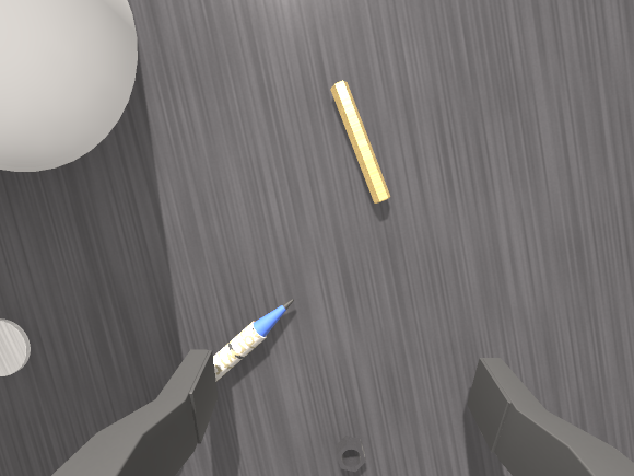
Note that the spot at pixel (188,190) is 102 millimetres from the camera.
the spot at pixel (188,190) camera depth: 102 millimetres
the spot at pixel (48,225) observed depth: 104 millimetres
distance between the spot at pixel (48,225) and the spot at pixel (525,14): 162 millimetres
